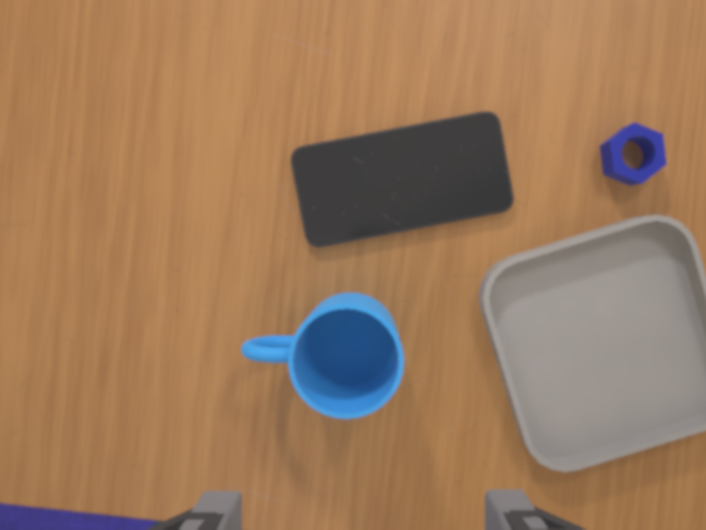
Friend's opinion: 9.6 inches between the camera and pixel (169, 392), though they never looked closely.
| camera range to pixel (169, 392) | 18.3 inches |
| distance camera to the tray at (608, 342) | 17.7 inches |
